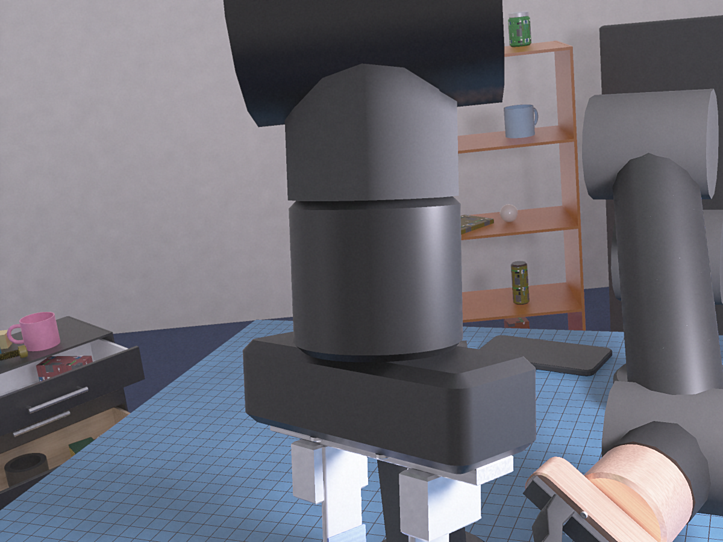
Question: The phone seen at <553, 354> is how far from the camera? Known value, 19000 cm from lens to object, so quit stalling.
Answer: 19000 cm can't be right. It looks like about 119 cm.

